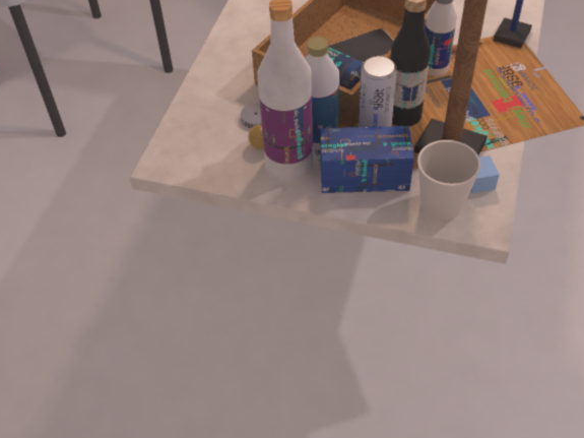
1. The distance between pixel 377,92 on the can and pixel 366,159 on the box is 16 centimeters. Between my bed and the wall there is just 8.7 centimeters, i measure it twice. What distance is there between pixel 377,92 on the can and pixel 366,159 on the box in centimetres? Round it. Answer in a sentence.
No need to estimate: it's 16 centimeters.
